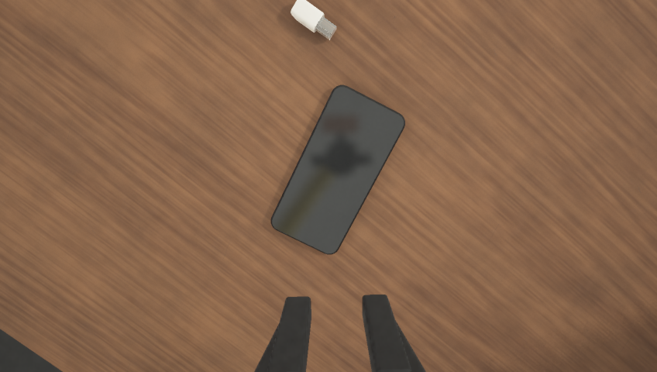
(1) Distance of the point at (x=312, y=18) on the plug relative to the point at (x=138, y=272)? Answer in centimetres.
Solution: 31.3 cm
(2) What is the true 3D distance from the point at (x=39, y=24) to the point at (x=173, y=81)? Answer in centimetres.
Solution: 13.2 cm
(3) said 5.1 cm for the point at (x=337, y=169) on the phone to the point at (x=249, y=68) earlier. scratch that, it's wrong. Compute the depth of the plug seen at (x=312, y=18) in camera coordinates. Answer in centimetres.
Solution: 26.9 cm
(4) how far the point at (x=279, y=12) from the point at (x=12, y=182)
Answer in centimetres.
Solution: 32.4 cm
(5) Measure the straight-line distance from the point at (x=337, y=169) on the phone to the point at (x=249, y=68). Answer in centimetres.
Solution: 12.5 cm
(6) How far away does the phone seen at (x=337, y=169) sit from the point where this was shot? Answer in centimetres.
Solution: 29.7 cm
